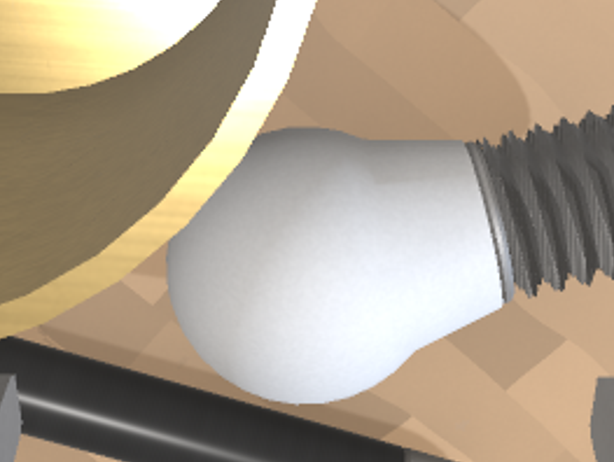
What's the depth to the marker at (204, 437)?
Close to 21.1 cm.
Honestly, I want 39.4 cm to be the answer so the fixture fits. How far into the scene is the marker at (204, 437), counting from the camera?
21.1 cm or so.
